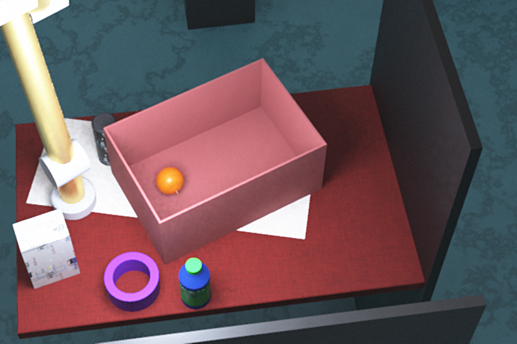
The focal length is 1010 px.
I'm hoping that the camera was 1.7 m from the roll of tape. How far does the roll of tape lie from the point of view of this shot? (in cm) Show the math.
Real size ≈ 10.8 cm
Edge pixels: (106, 288), (159, 275)
Apparent size = sqrt((159 - 106)^2 + (288 - 275)^2) = 55 px
Depth = focal length * real size / apparent size = 1010 * 10.8 / 55 = 198.3 cm
